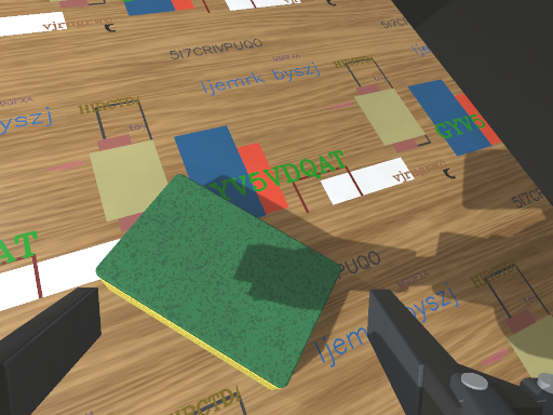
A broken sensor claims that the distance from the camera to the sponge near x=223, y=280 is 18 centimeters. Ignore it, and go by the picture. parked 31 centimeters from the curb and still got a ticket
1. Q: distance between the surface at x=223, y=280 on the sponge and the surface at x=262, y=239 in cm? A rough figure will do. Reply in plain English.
The 3D distance between the surface at x=223, y=280 on the sponge and the surface at x=262, y=239 comes to 3 centimeters.
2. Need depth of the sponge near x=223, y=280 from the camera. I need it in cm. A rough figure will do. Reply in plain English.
The camera is separated from the sponge near x=223, y=280 by 20 centimeters.
